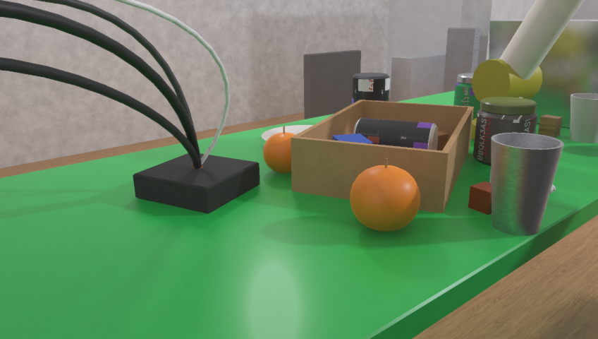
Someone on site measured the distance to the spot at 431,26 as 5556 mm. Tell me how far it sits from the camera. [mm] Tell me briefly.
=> Based on your figure, 5556 mm.
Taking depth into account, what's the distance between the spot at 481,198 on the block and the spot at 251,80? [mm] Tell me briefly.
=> Straight line: 4322 mm.
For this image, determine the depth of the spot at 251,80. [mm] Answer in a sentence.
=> That's 4881 mm.
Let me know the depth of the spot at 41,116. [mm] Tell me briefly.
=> 3704 mm.
